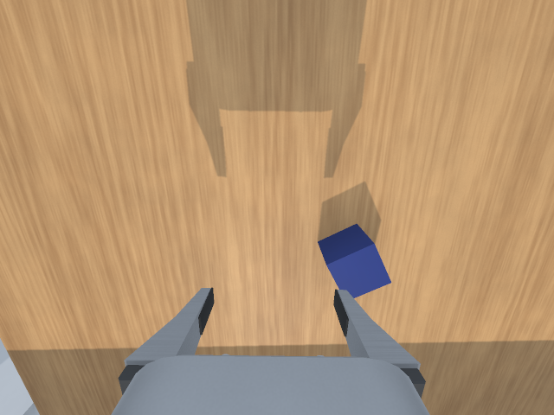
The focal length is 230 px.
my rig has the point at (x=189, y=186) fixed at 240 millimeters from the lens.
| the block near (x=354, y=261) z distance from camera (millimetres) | 215 |
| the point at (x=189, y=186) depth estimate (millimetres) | 240 |
